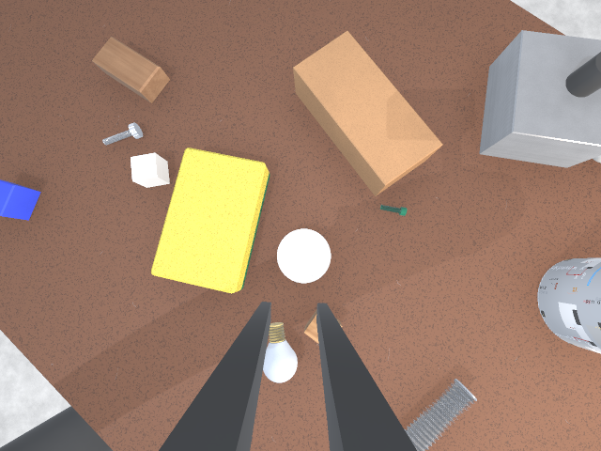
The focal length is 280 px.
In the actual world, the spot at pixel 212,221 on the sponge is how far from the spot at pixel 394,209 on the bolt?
0.161m

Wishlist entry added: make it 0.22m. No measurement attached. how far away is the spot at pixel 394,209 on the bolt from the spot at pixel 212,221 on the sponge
0.161m

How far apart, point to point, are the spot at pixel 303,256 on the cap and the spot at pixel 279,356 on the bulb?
0.083m

